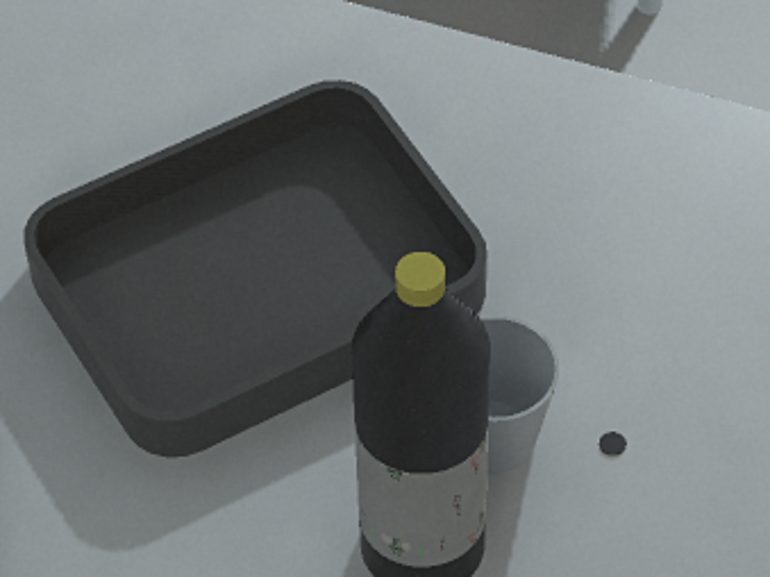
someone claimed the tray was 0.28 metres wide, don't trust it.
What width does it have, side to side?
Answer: 0.31 metres
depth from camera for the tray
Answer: 2 metres
